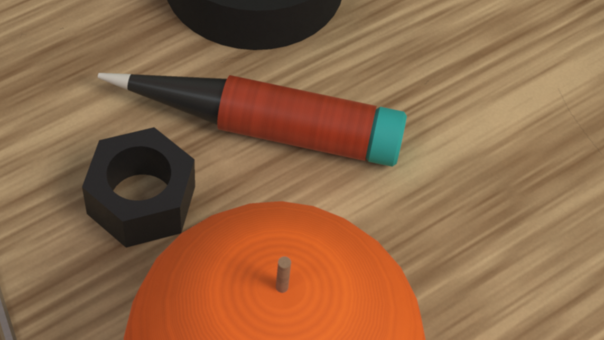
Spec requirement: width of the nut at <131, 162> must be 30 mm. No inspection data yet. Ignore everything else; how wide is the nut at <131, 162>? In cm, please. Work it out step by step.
Depth ≈ 29.5 cm
Edge pixels: (84, 200), (194, 174)
Size in pixels = √((194 - 84)² + (200 - 174)²) = 113 px
Focal length ≈ 1150 px
True size = depth · size in pixels / focal length = 29.5 · 113 / 1150 = 2.9 cm
